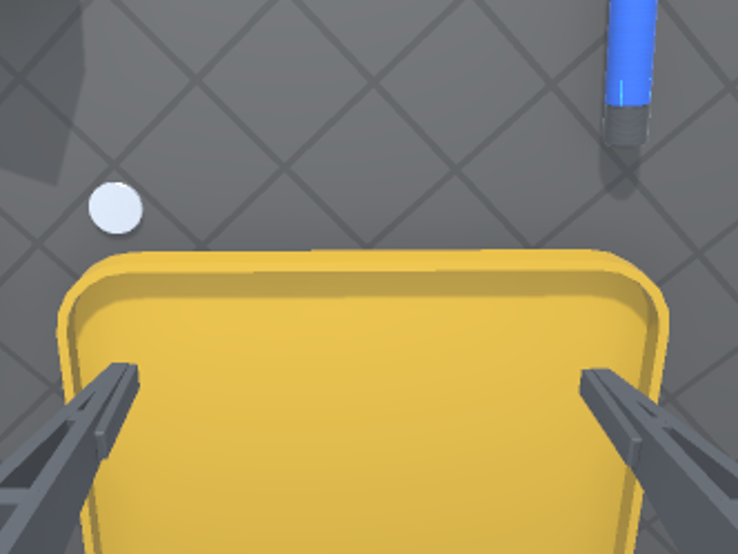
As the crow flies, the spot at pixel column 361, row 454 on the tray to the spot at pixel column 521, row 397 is 2.6 inches.
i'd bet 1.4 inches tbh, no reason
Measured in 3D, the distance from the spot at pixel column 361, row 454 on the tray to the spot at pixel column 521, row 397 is 2.6 inches.
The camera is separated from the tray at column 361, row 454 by 10.5 inches.
